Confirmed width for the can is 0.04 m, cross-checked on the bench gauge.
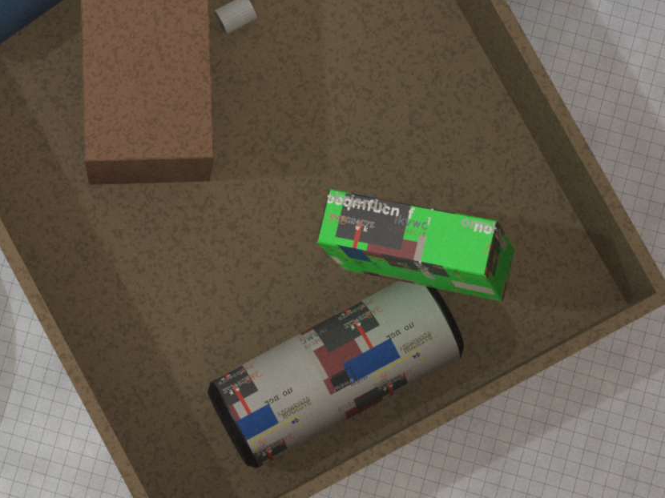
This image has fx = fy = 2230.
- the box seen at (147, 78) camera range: 0.9 m
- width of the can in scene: 0.04 m
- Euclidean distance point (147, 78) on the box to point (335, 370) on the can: 0.14 m
